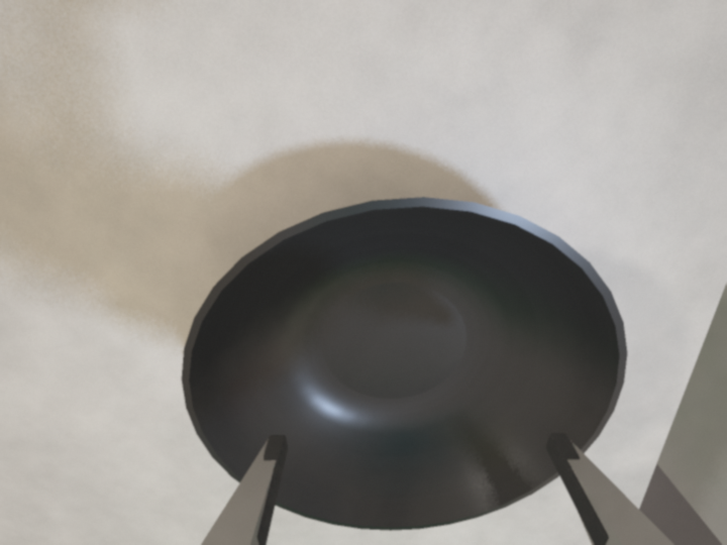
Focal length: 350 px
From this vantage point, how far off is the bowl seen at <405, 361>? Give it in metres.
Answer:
That's 0.193 m.
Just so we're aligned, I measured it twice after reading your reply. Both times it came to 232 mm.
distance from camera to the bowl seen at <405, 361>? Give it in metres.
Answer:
I'll go with the given 0.232 m.
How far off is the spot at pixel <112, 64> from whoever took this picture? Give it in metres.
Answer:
The depth is 0.159 m.
